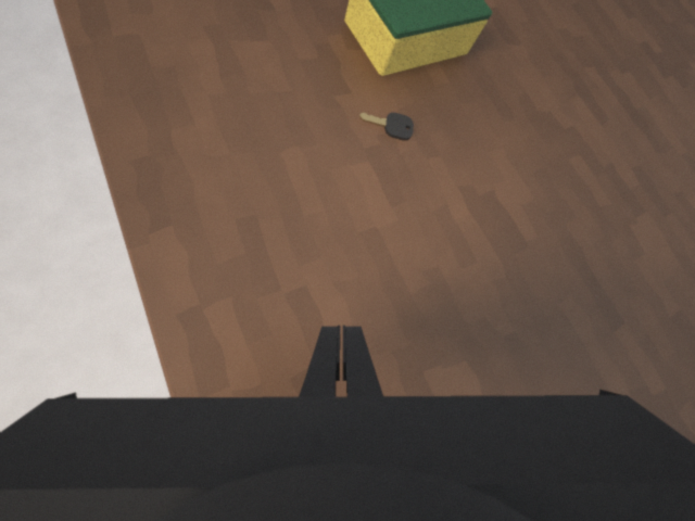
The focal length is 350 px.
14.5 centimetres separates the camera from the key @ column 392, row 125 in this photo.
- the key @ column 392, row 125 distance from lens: 14.5 centimetres
